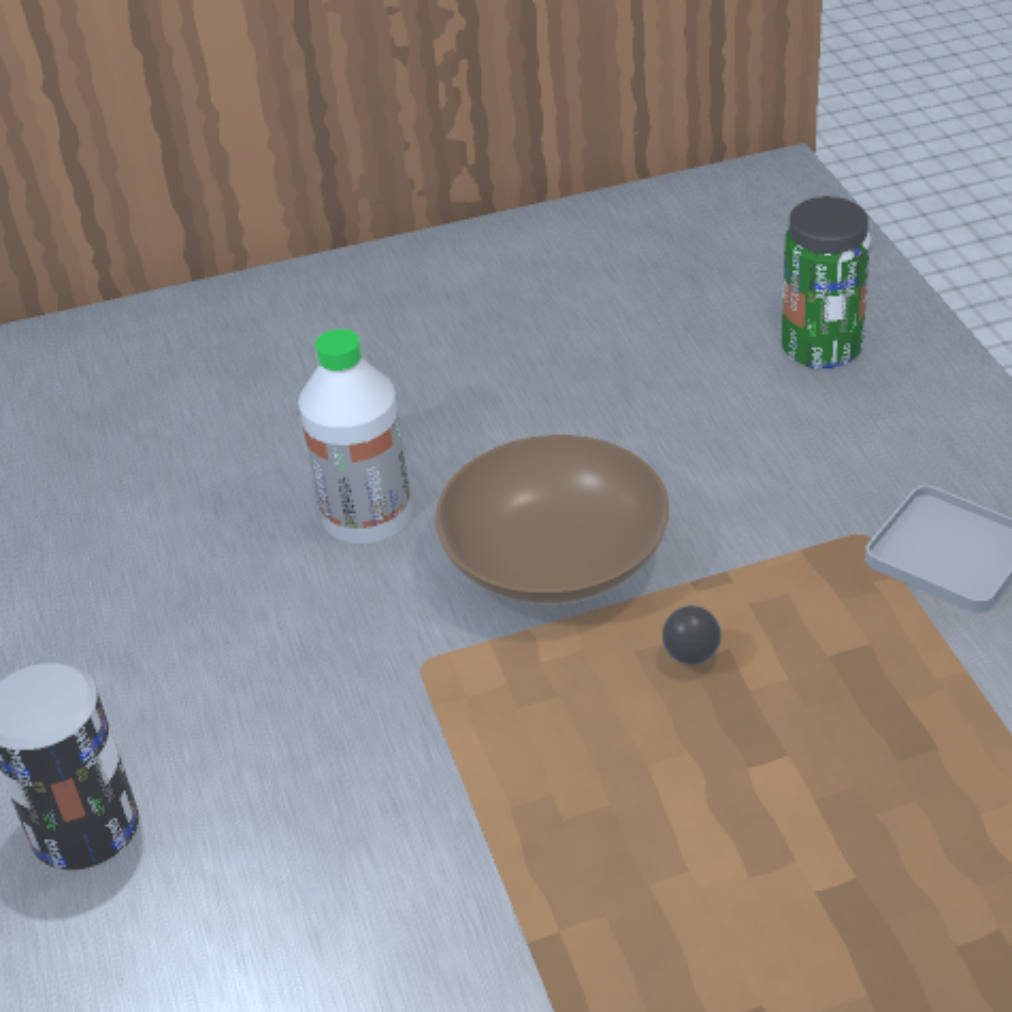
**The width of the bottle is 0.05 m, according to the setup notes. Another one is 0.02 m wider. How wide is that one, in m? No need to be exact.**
0.07 m

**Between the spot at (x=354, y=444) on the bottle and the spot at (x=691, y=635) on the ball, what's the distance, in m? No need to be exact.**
0.21 m

